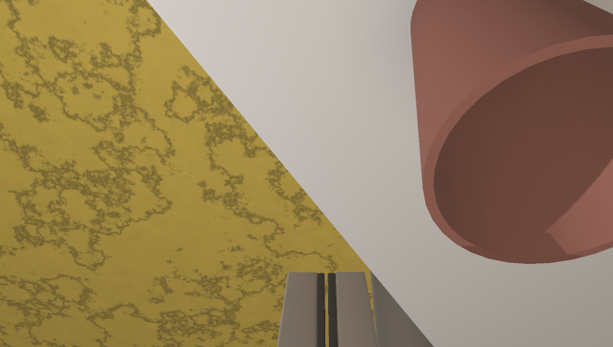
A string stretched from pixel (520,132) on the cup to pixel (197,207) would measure 1.223m.
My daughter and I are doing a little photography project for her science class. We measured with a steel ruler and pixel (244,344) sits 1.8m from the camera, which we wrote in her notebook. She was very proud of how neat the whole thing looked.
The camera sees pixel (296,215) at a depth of 1.374m.
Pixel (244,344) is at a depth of 1.8m.
